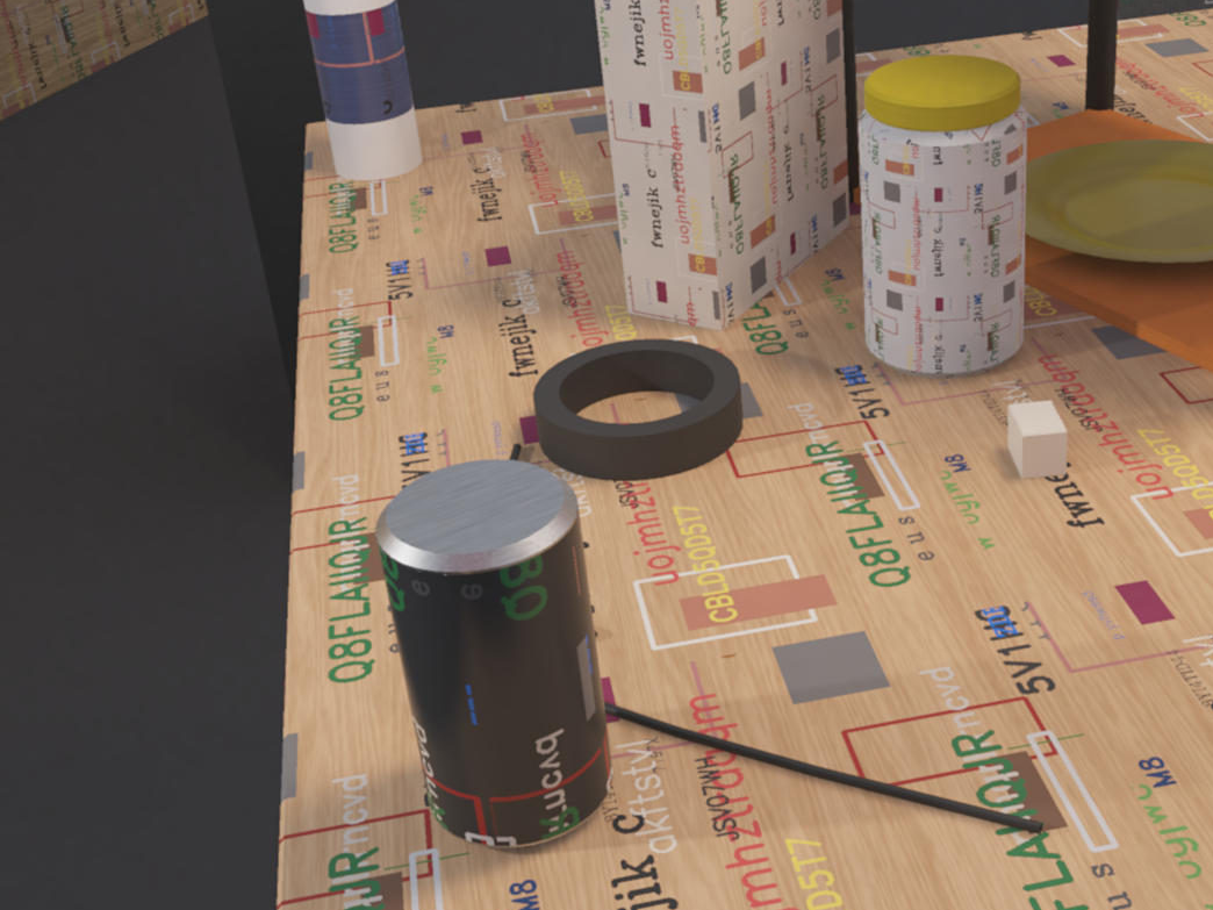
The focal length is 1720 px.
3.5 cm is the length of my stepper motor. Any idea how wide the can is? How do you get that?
Depth ≈ 57.0 cm
Endpoints: (403, 672), (594, 634)
Apparent size = √((594 - 403)² + (672 - 634)²) = 195 px
True size = depth × apparent size / focal length = 57.0 × 195 / 1720 = 6.5 cm
